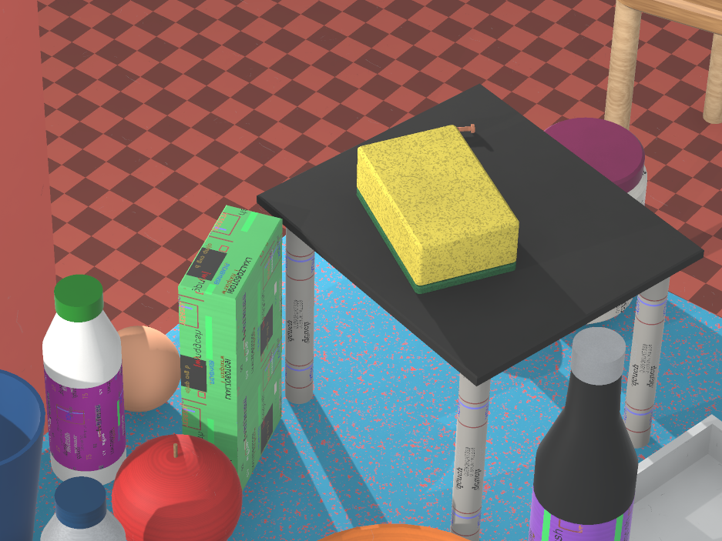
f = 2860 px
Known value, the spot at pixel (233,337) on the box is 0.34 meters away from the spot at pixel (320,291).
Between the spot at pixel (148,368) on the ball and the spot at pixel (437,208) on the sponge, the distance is 0.33 meters.
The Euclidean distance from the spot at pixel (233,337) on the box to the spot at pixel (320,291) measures 0.34 meters.
